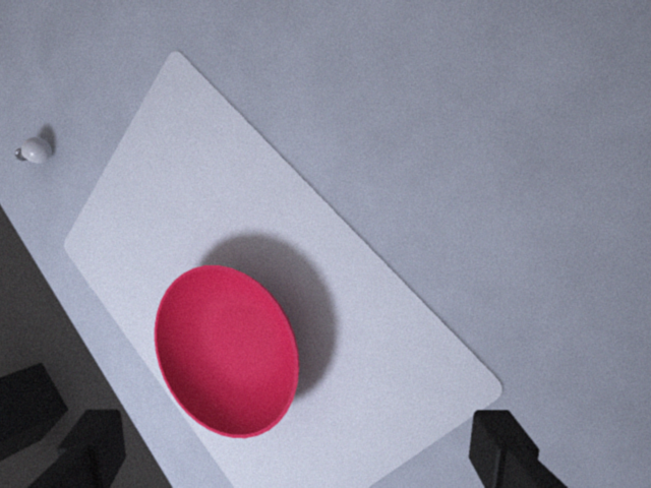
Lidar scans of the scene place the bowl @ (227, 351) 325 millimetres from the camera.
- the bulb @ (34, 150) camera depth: 370 millimetres
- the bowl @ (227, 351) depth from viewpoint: 325 millimetres
